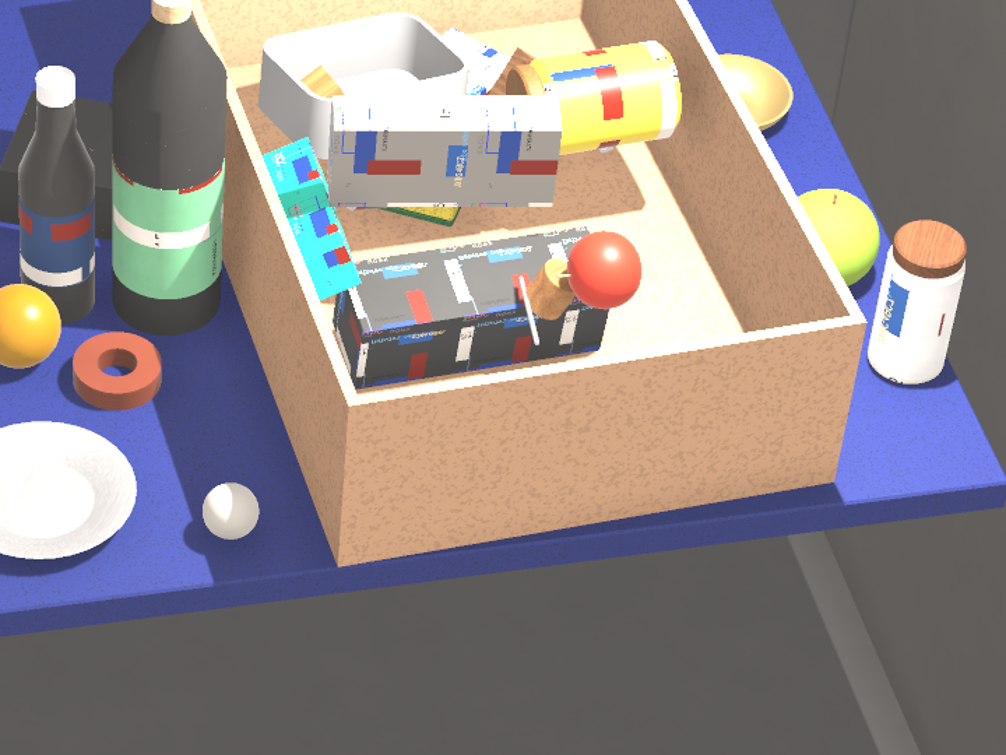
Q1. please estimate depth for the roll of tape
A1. About 2.76 m.

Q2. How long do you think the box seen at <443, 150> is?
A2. About 0.18 m.

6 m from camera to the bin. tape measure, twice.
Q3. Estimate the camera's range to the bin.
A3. 6 m.

